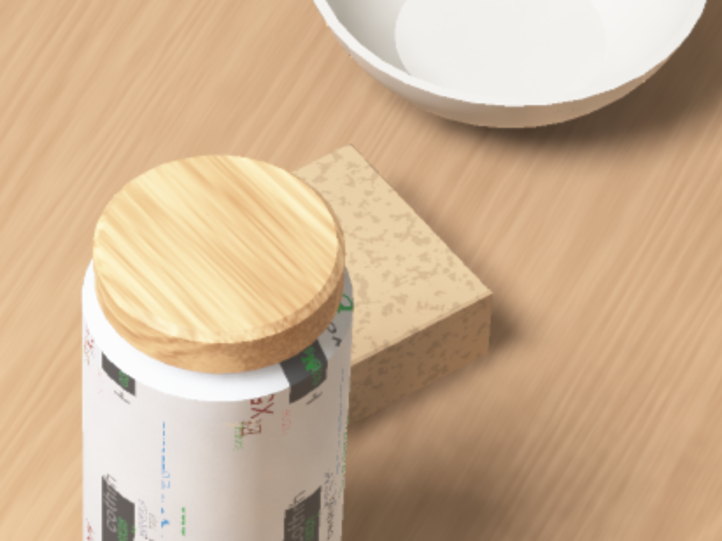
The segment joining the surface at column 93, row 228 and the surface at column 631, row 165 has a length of 0.15 metres.
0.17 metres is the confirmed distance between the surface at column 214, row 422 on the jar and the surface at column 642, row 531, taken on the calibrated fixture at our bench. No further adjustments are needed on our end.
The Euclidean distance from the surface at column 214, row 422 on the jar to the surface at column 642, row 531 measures 0.17 metres.
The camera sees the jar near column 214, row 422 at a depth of 1.28 metres.
